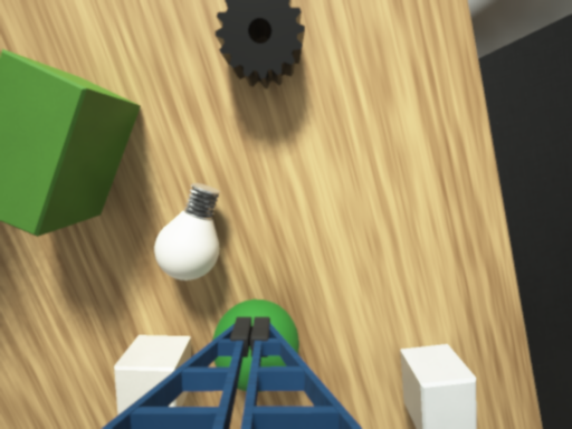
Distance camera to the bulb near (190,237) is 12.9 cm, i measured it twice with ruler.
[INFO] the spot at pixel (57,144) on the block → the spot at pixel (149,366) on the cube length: 9.4 cm.
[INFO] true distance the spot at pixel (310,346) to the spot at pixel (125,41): 16.2 cm.
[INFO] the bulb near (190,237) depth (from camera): 12.9 cm.
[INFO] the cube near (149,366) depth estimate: 13.8 cm.
